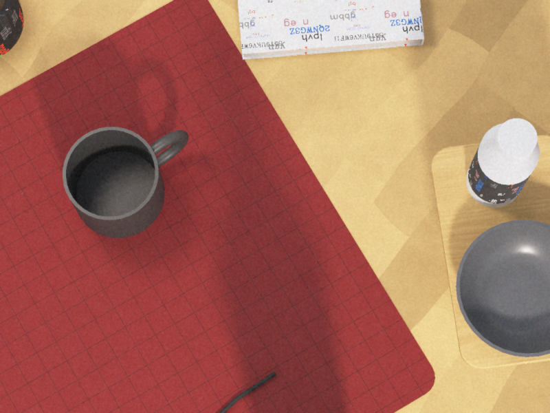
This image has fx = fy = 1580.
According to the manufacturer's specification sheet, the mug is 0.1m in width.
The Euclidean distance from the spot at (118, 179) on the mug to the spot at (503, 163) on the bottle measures 0.4m.
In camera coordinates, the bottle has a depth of 1.3m.
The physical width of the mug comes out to 0.1m.
